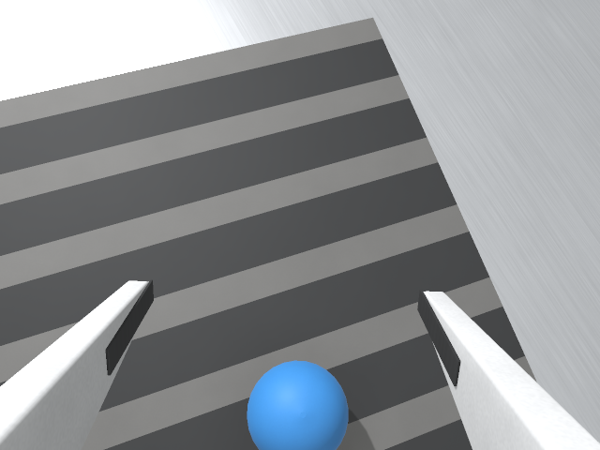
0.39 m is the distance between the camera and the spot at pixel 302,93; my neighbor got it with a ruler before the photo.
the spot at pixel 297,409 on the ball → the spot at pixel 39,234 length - 0.2 m
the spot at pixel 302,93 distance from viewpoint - 0.39 m
